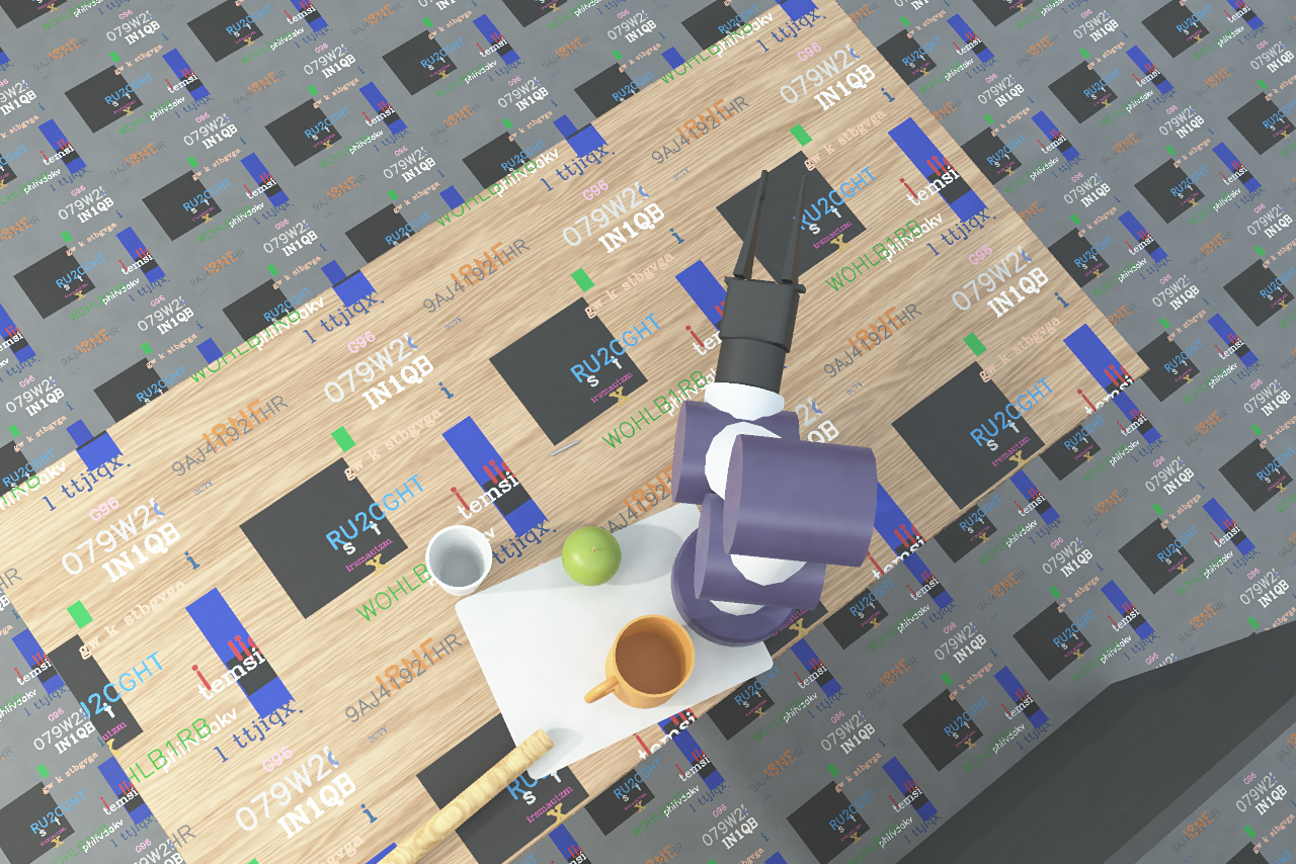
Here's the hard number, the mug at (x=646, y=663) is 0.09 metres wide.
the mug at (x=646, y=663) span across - 0.09 metres
